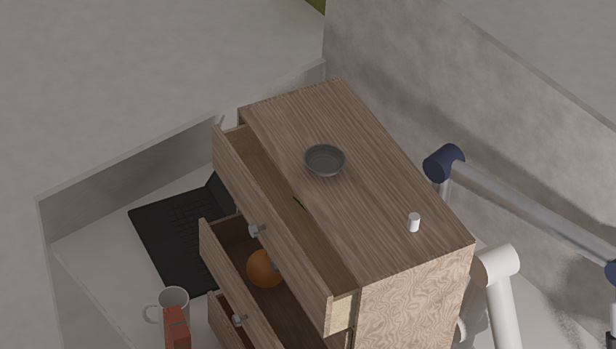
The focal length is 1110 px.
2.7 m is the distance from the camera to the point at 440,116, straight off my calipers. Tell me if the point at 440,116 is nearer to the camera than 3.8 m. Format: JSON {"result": true}
